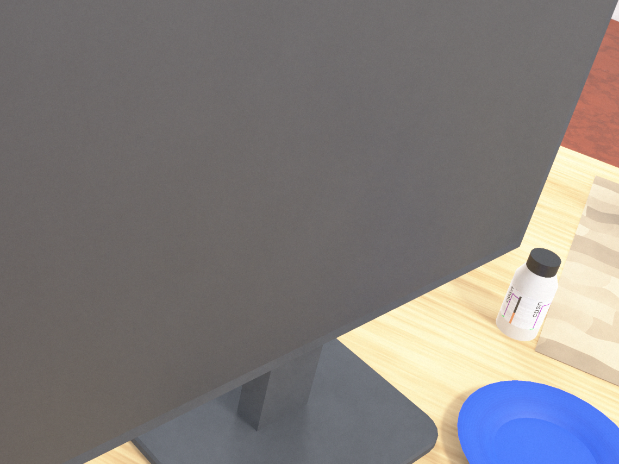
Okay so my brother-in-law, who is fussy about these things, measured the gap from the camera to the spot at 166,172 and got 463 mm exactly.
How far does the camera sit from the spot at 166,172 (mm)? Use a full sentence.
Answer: The distance from the camera to the spot at 166,172 is 463 mm.
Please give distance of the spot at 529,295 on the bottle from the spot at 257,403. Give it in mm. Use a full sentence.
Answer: The straight-line distance between the spot at 529,295 on the bottle and the spot at 257,403 is 306 mm.
